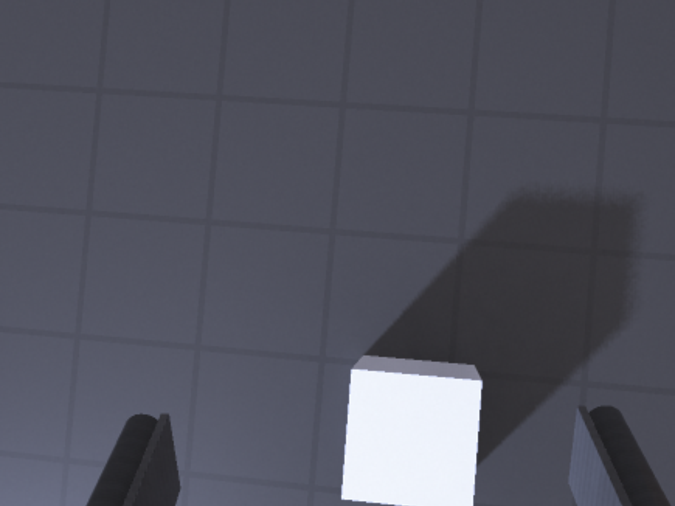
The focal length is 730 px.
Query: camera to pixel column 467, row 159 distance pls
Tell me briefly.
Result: Estimated at 254mm.
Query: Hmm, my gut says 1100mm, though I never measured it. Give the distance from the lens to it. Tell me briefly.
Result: Maybe 254mm.
